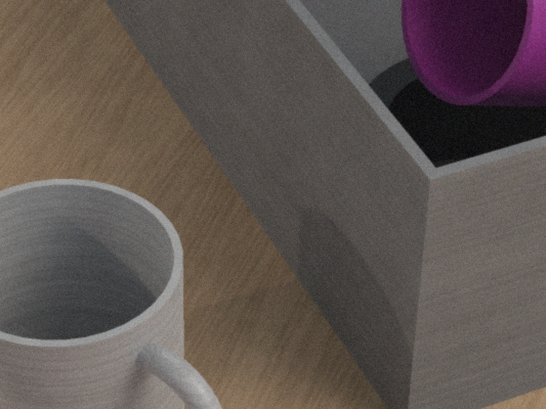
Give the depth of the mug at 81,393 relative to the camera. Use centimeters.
67
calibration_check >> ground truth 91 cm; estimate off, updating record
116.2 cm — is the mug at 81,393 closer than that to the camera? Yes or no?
Yes
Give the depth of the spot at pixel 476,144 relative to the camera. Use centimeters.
115.9
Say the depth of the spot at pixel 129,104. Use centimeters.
120.3
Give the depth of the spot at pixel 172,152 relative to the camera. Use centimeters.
117.1
